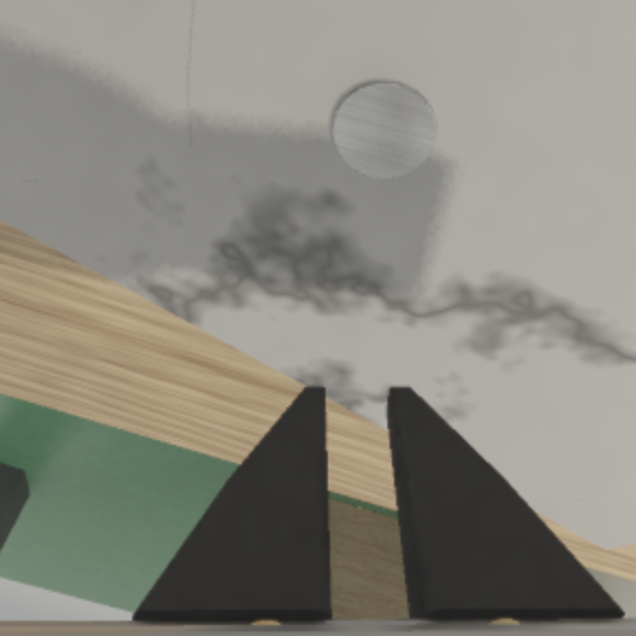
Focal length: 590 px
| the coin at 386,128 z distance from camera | 144 mm |
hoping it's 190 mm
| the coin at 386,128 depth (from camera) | 144 mm |
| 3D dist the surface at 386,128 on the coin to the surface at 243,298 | 80 mm |
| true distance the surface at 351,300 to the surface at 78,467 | 2493 mm |
